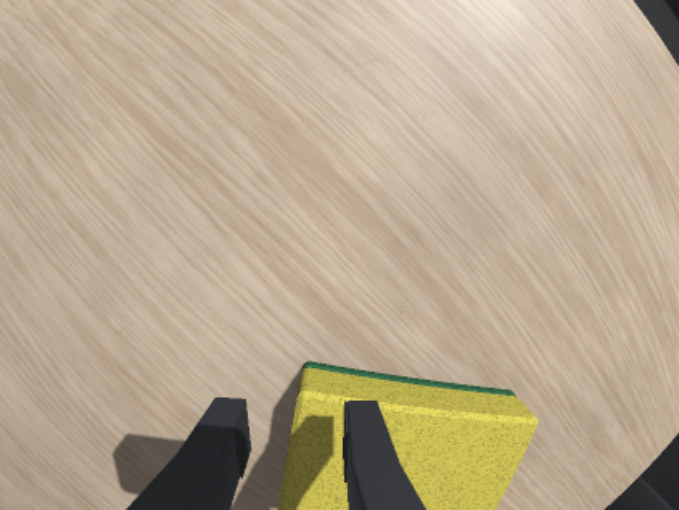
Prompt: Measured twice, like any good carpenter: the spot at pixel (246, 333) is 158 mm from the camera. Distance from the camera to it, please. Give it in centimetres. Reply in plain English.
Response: The depth at the spot at pixel (246, 333) is 15.8 cm.

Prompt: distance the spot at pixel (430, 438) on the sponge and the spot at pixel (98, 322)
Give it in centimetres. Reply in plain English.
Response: The segment joining the spot at pixel (430, 438) on the sponge and the spot at pixel (98, 322) has a length of 16.1 cm.

